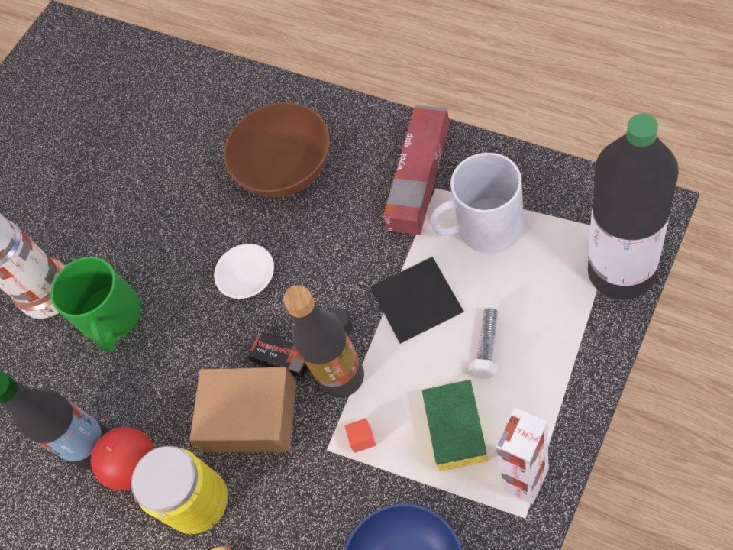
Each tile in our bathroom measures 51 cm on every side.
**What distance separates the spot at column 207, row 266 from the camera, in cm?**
about 127.9 cm

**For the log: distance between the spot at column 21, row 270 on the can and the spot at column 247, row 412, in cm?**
about 36.5 cm

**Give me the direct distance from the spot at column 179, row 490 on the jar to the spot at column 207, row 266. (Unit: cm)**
about 37 cm

